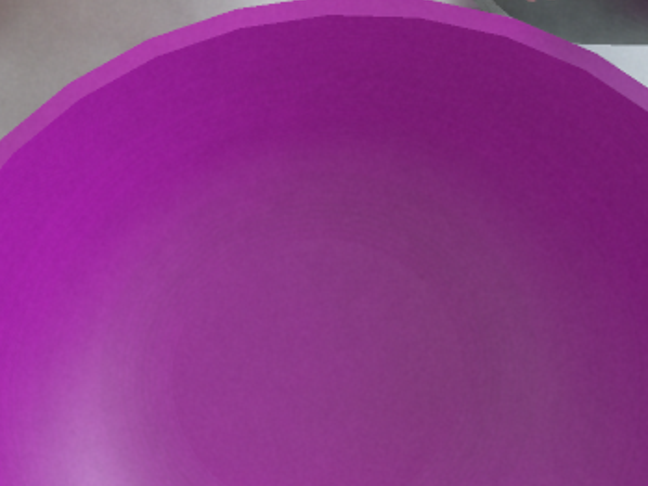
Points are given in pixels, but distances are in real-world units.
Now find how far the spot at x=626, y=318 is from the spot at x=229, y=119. The distance is about 9.2cm.
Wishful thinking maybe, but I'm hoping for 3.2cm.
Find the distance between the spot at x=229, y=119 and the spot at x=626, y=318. The distance is about 9.2cm.
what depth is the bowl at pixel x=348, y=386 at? Depth: 22.8cm.
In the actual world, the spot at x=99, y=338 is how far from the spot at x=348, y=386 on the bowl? Estimated: 5.9cm.
